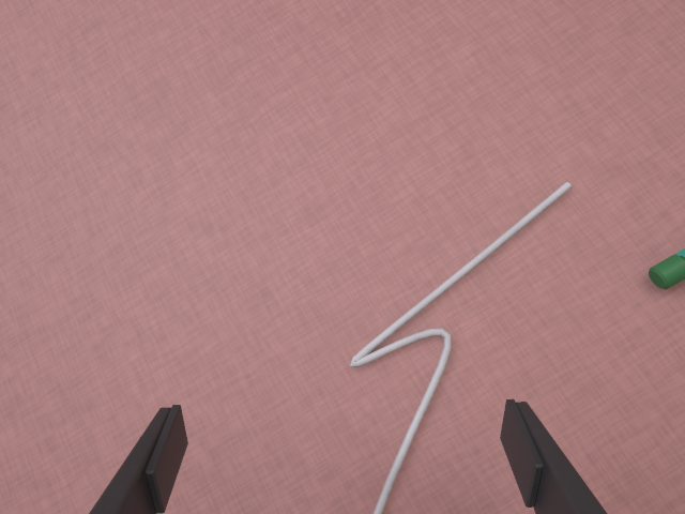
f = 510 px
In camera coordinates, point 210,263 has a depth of 0.24 metres.
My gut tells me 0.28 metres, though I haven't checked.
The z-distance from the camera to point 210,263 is 0.24 metres.
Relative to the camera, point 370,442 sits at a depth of 0.211 metres.
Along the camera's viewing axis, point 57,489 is 0.228 metres out.
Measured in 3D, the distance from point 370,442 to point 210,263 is 0.108 metres.
